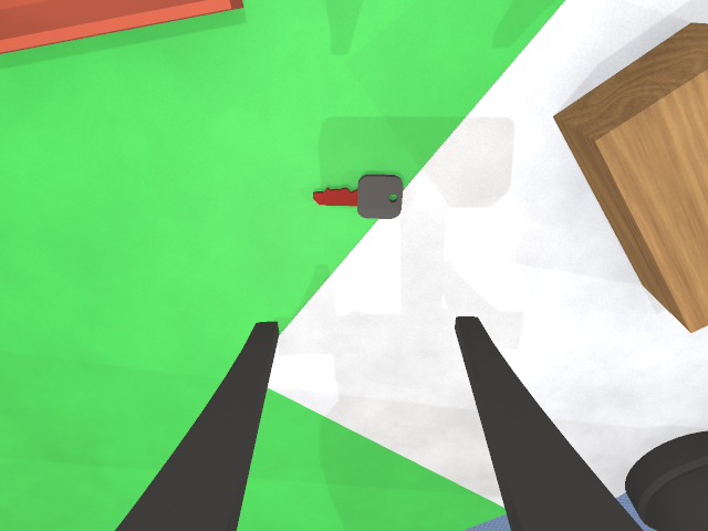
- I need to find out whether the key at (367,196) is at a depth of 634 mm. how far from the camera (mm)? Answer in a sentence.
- The depth is 206 mm.
